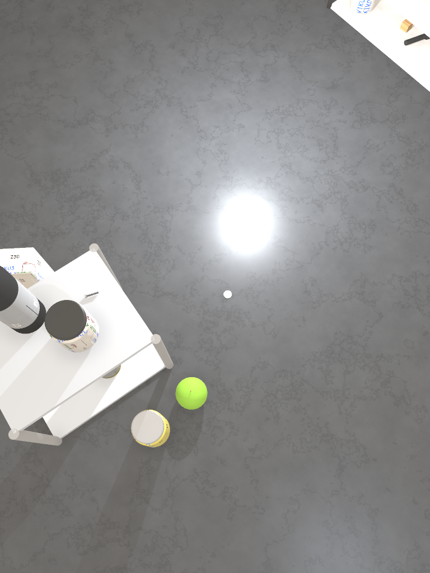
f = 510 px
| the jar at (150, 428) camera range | 1111 millimeters. |
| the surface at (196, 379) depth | 1205 millimeters. |
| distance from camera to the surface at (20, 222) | 1413 millimeters. |
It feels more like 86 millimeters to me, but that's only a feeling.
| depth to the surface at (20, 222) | 1413 millimeters. |
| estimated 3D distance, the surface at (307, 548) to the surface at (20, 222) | 1094 millimeters. |
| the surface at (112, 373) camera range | 1226 millimeters. |
